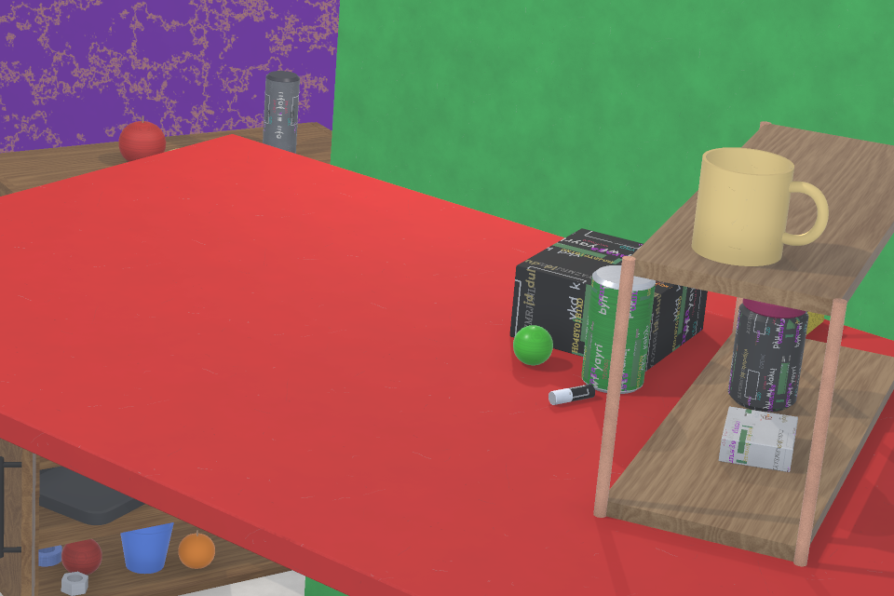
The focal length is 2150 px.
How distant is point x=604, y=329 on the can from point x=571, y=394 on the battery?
8 centimeters
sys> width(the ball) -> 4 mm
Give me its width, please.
About 4 centimeters, going by the photo. Is 4 mm a typo?
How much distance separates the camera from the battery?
220 centimeters
